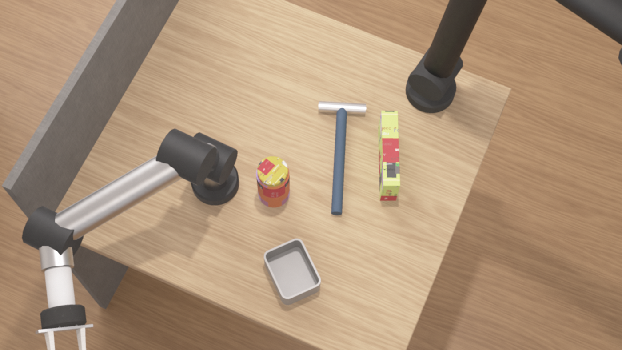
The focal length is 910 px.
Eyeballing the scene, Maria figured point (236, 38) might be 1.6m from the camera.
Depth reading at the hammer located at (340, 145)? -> 2.08m
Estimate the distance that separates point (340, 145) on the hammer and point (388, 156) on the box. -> 0.14m
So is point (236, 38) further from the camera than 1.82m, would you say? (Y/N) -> Y
